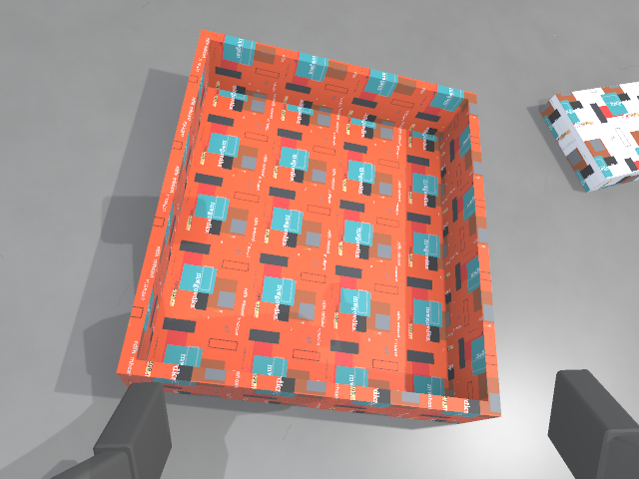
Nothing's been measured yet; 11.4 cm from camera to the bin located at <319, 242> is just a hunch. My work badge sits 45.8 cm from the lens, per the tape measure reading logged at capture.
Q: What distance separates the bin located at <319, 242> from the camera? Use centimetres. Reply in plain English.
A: The range from the camera to the bin located at <319, 242> is 37.9 centimetres.
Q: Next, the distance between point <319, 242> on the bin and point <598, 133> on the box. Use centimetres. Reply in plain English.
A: Straight-line distance, point <319, 242> on the bin to point <598, 133> on the box: 29.2 centimetres.
